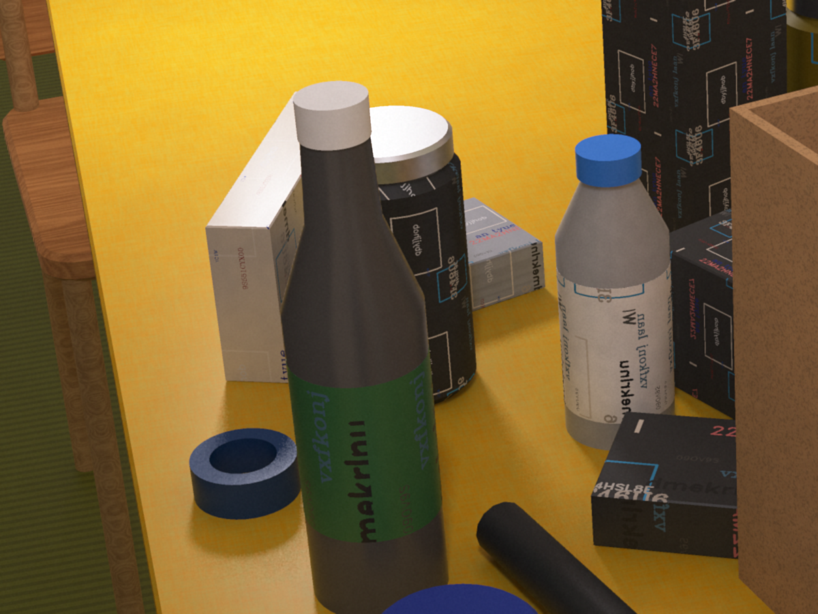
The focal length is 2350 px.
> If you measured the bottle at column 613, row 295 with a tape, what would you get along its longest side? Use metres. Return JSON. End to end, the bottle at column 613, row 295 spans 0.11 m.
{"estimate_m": 0.11}
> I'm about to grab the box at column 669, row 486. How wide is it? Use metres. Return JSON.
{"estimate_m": 0.049}
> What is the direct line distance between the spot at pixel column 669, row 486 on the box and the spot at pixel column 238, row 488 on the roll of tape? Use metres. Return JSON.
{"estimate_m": 0.159}
